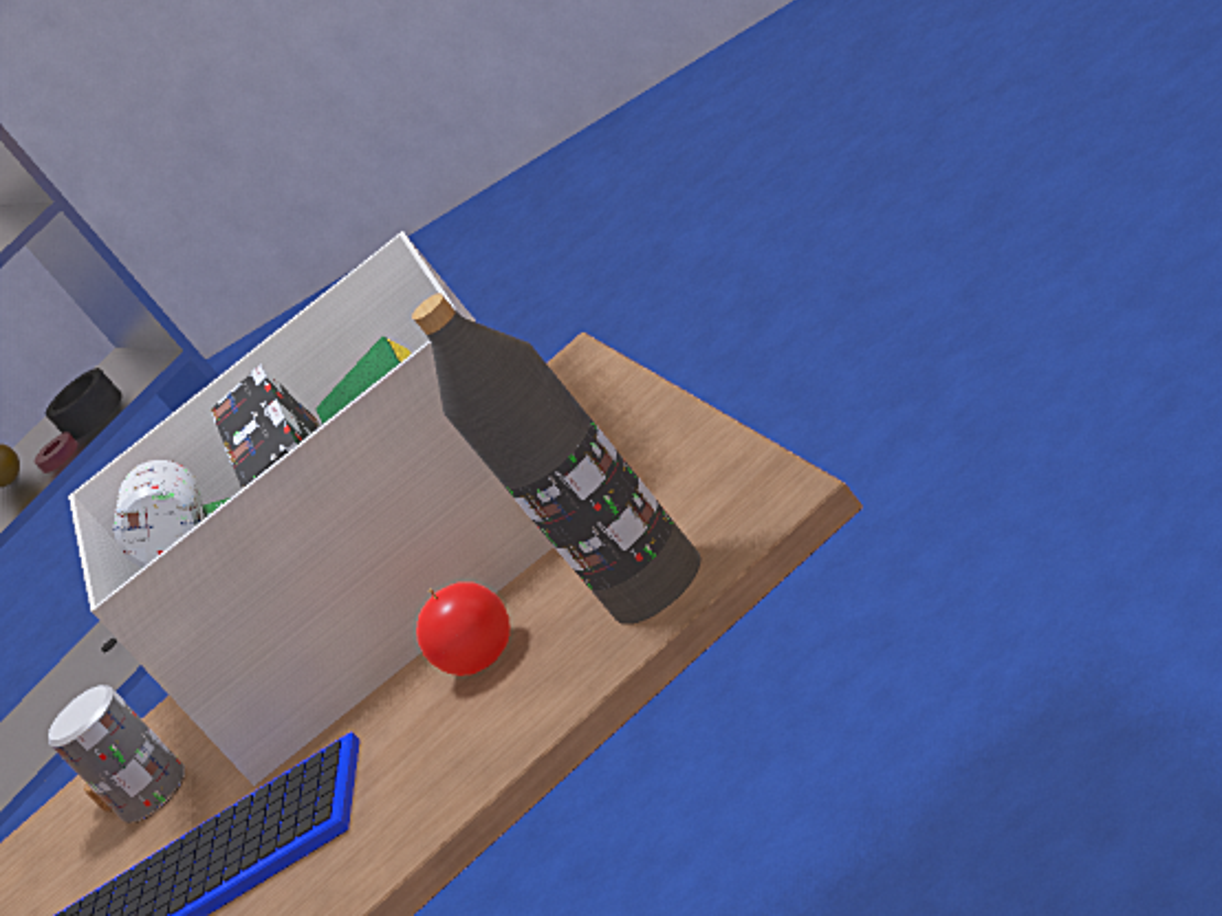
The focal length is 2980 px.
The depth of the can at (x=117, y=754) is 2.67 metres.
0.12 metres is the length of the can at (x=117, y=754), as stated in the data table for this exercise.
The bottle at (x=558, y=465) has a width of 0.08 metres.
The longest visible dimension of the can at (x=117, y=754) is 0.12 metres.
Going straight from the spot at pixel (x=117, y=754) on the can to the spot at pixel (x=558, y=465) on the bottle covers 0.57 metres.
